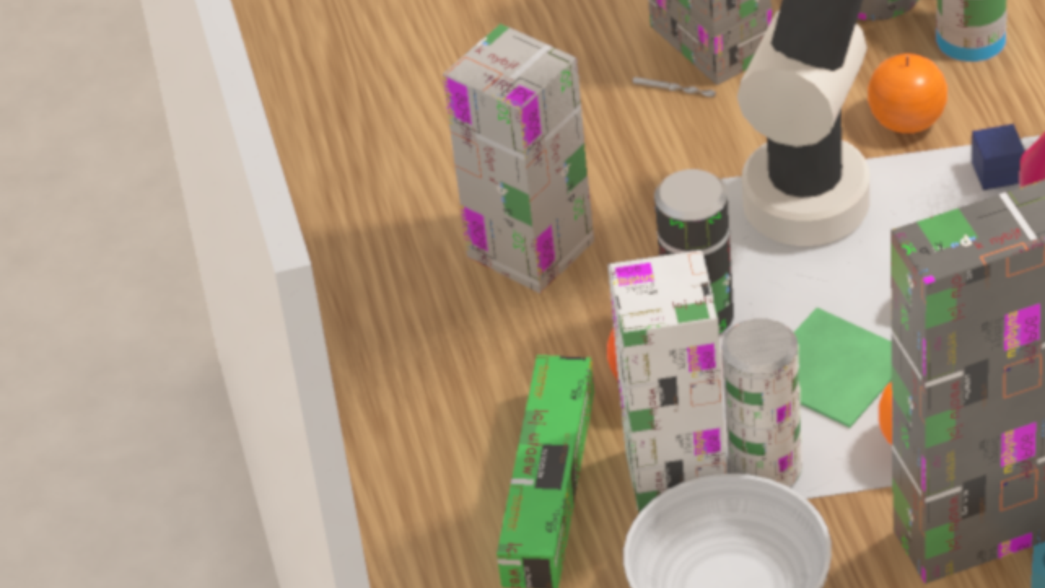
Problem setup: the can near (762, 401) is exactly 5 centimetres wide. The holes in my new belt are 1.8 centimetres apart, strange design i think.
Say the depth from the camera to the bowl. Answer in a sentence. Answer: The bowl sits 221 centimetres from the camera.
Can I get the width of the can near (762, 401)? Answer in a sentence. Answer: In reality, the can near (762, 401) is 5 centimetres wide.
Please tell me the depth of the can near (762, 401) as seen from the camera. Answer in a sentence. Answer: The can near (762, 401) is at a depth of 218 centimetres.
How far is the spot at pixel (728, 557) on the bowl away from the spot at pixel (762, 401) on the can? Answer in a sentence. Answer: The direct distance between the spot at pixel (728, 557) on the bowl and the spot at pixel (762, 401) on the can works out to 11 centimetres.
